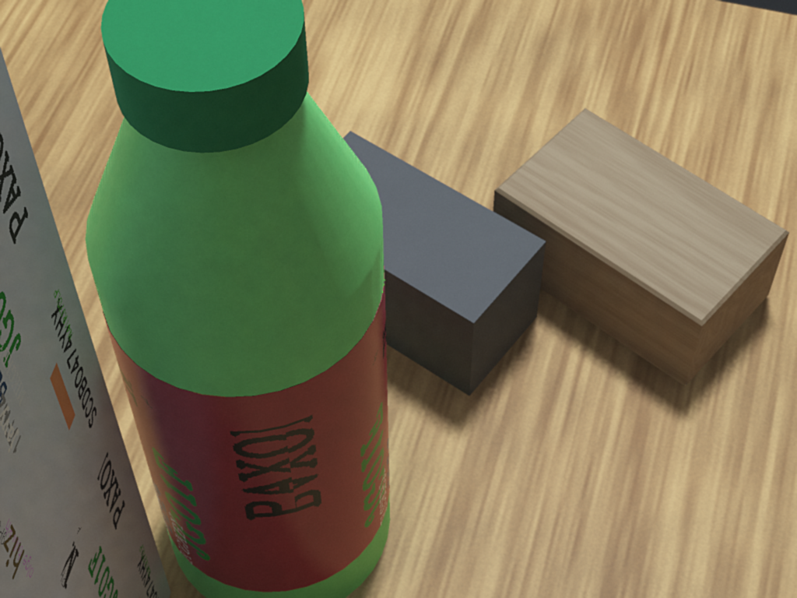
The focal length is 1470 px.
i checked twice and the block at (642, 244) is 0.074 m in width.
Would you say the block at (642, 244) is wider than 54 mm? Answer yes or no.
Yes

